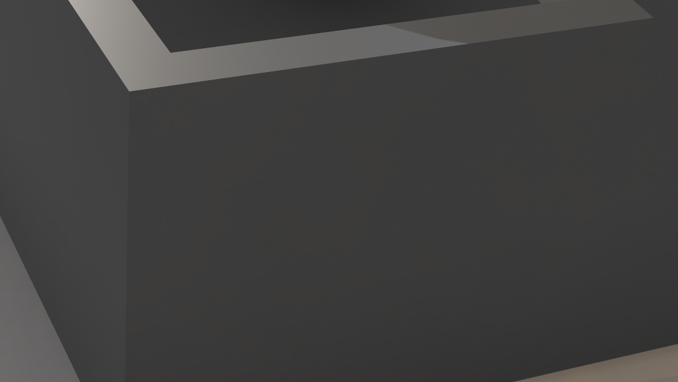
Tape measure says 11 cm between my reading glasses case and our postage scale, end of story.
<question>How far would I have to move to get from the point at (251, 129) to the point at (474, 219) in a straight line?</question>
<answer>Close to 5 cm.</answer>
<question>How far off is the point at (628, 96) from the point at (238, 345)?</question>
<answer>About 8.1 cm, straight-line.</answer>
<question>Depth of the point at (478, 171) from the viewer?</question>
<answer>Somewhere near 28.6 cm.</answer>
